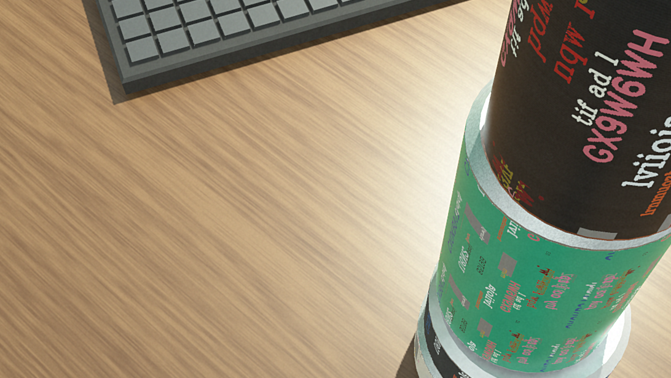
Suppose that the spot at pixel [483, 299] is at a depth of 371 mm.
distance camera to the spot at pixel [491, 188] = 313 mm
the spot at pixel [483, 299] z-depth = 371 mm
